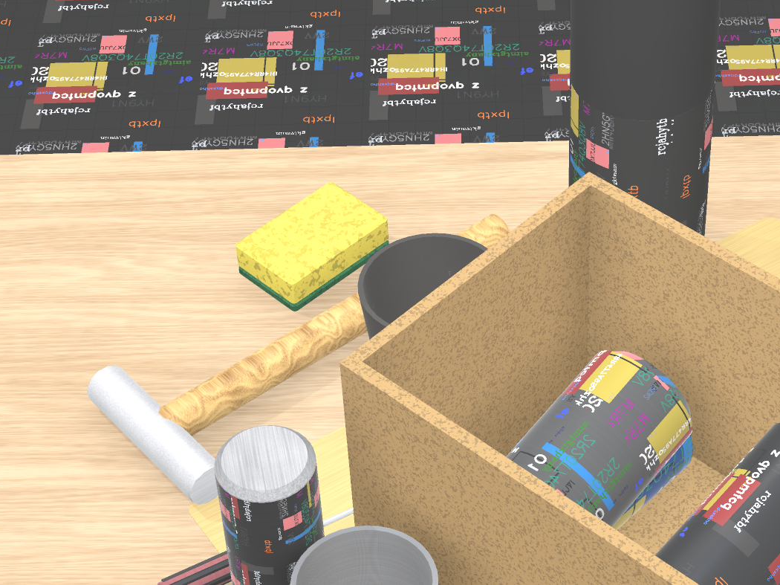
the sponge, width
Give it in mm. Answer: 60
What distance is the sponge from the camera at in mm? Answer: 1414
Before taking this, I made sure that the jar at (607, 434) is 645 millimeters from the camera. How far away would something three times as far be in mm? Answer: 1935
